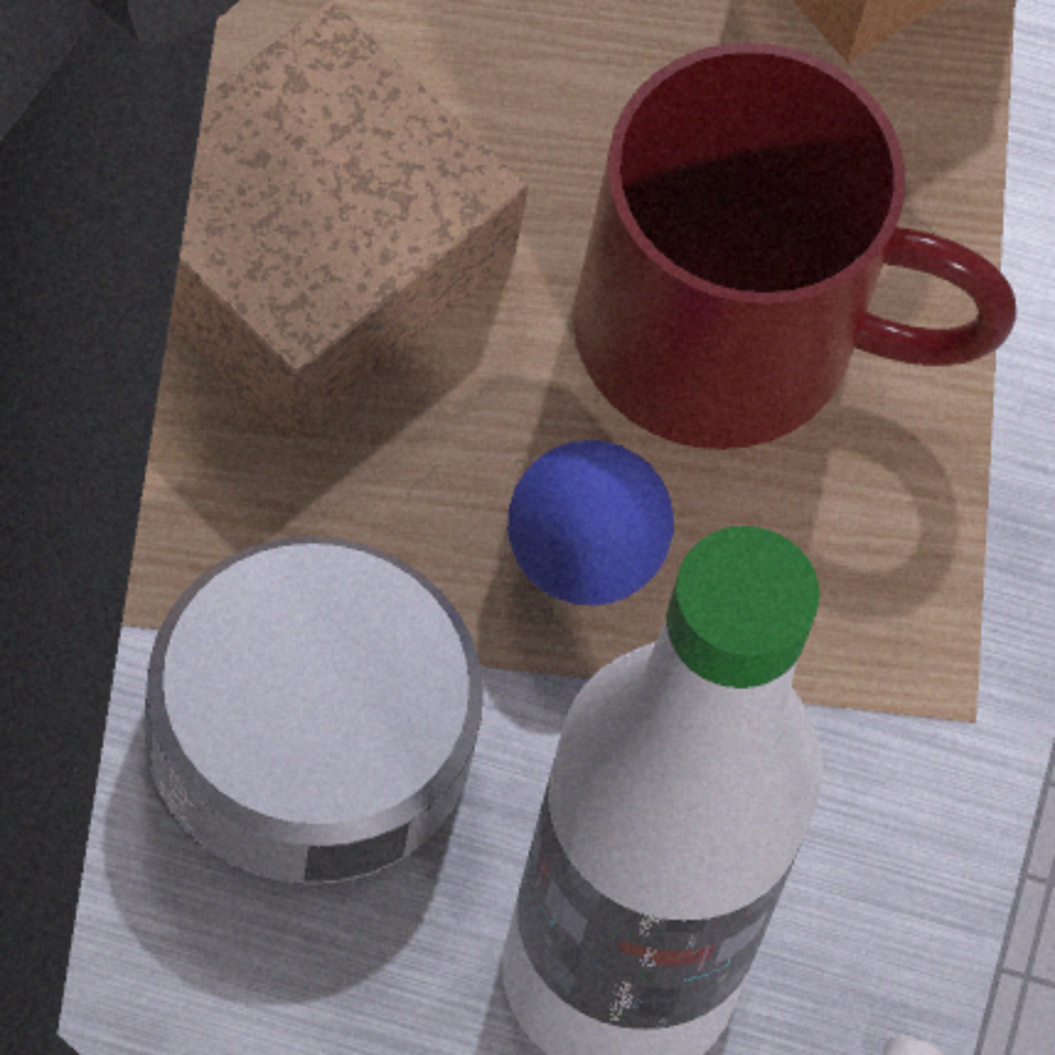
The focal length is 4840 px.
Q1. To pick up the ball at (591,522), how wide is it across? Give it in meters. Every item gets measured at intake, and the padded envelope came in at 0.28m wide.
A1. 0.04

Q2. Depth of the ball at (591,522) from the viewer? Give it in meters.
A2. 1.23

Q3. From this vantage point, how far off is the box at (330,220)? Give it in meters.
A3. 1.26

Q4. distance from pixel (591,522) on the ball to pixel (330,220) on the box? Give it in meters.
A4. 0.11

